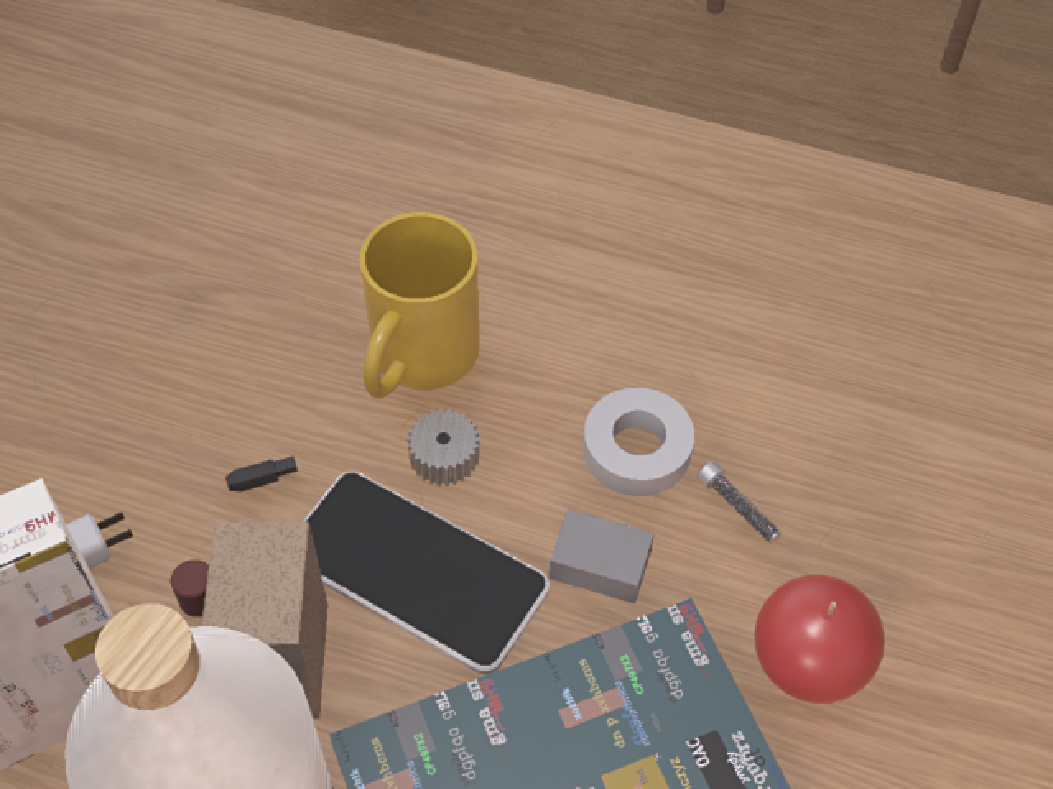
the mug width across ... 0.07 m
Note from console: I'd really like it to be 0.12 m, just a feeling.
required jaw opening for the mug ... 0.07 m
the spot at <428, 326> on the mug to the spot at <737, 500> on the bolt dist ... 0.21 m
